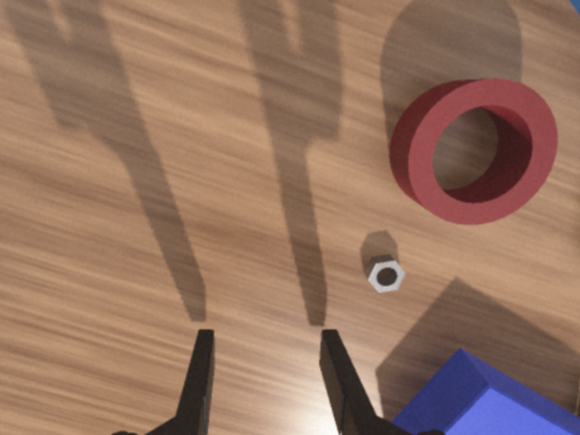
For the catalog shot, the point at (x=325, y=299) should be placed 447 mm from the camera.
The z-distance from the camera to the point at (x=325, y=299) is 168 mm.
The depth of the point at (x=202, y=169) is 146 mm.
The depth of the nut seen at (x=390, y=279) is 164 mm.
